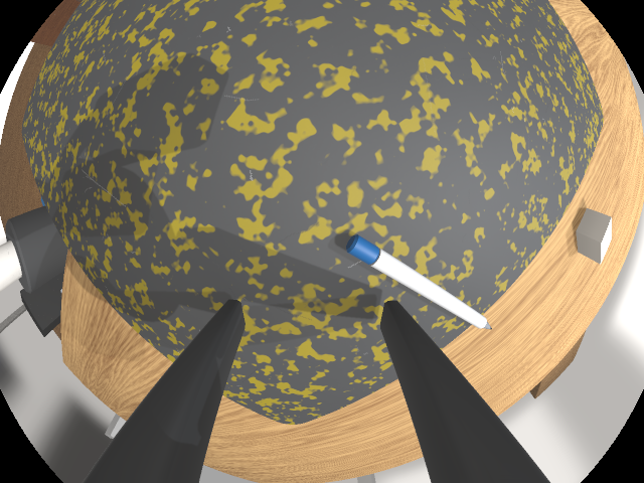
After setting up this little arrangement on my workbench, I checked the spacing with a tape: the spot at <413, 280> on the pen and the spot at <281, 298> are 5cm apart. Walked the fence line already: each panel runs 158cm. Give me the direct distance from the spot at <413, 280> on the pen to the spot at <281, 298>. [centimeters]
According to the information above, 5cm.
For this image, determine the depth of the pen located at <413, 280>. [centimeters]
That's 7cm.
